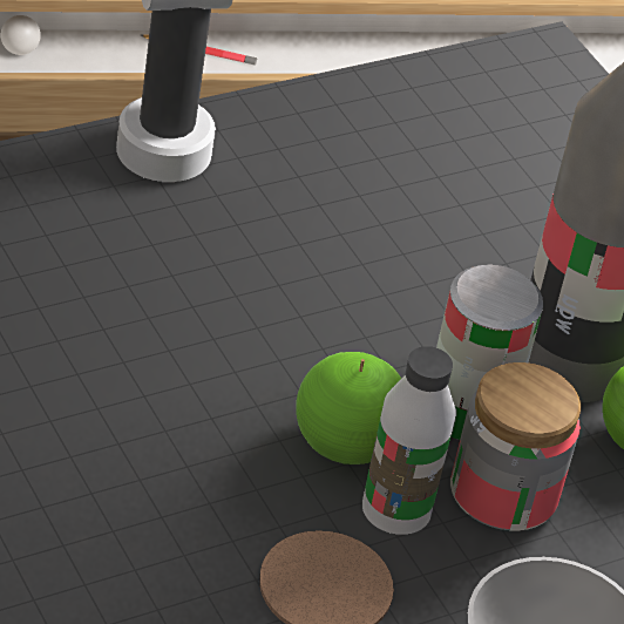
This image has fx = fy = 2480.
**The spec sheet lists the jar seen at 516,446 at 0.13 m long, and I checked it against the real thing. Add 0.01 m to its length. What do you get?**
0.14 m

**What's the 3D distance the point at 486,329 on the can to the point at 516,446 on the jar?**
Roughly 0.1 m

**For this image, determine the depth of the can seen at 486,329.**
Roughly 1.93 m

